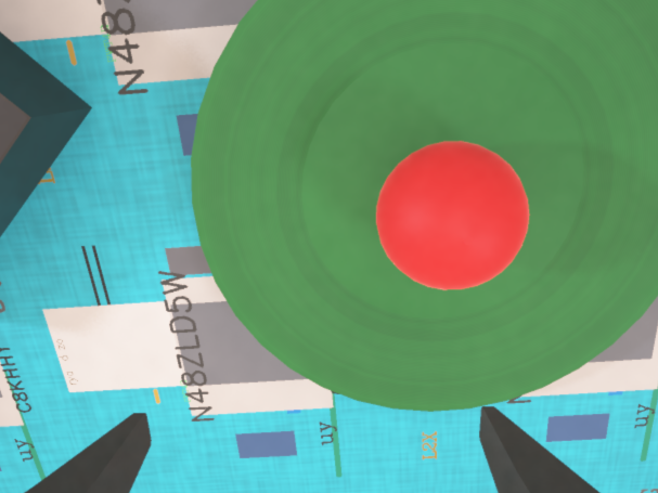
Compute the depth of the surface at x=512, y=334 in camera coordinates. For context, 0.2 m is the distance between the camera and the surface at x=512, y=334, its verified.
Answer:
0.2 m.
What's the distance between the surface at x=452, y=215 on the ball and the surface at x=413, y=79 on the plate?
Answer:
Around 0.06 m.
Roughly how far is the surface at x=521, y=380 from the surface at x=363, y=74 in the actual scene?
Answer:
Around 0.139 m.
